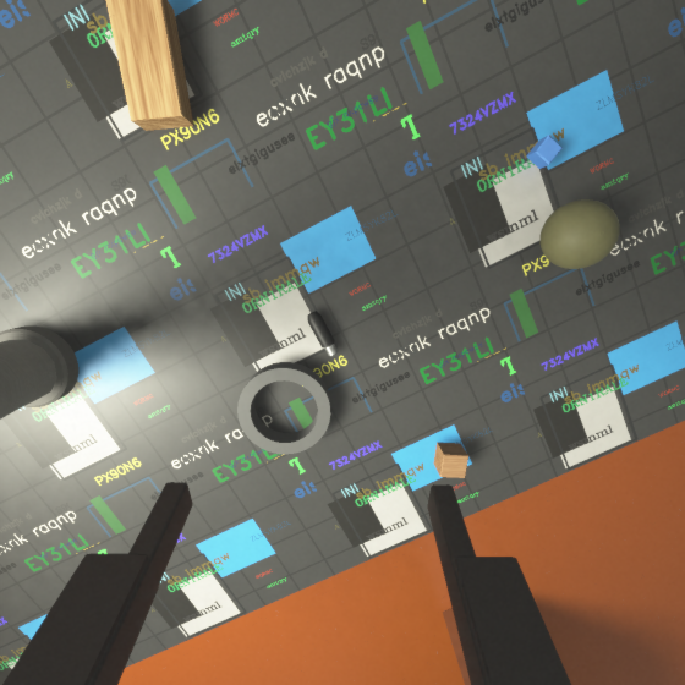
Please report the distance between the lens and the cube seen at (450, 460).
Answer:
16.5 inches.
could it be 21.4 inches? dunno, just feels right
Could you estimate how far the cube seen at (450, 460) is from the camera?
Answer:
16.5 inches.
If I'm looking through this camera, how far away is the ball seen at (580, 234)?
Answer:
13.1 inches.
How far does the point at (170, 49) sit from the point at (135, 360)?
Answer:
12.1 inches.
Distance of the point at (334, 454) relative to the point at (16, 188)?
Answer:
17.5 inches.
